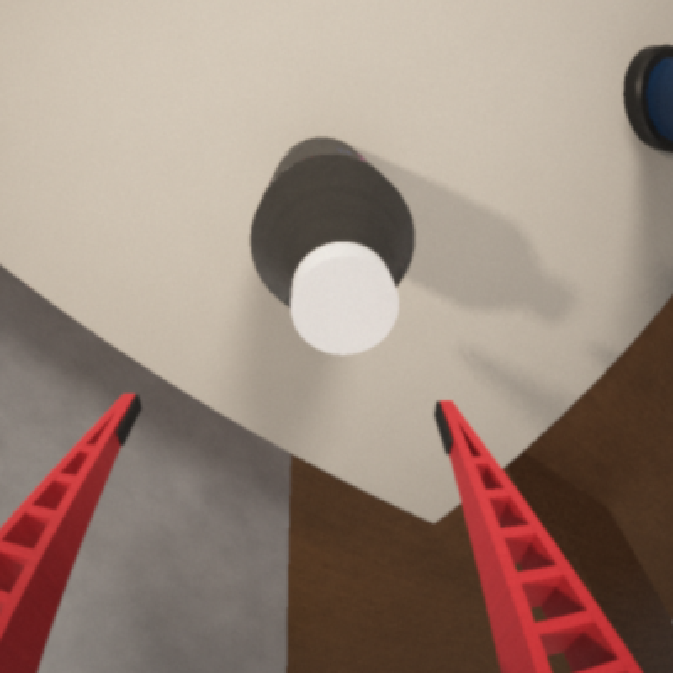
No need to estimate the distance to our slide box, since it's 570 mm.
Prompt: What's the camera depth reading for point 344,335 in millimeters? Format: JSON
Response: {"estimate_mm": 131}

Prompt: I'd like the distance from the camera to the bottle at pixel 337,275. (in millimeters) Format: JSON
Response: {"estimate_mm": 122}

